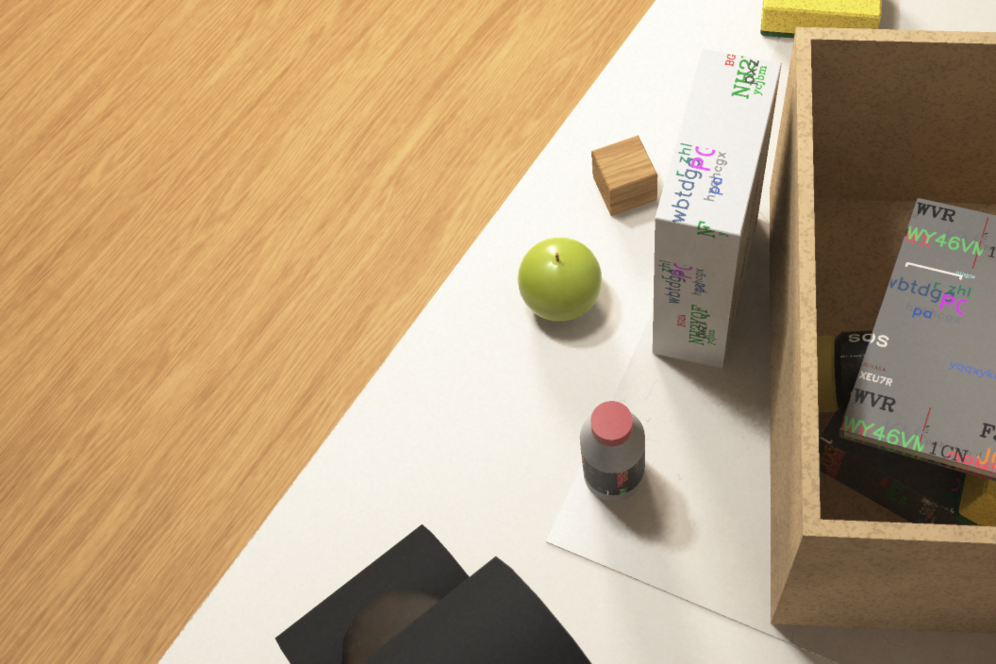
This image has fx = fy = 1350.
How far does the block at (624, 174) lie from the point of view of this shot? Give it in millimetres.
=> 1131 millimetres
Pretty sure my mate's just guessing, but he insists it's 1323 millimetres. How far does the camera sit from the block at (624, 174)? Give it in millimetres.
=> 1131 millimetres
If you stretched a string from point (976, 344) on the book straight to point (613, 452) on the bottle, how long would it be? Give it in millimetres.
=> 266 millimetres
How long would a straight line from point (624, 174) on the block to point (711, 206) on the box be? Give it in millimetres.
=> 231 millimetres
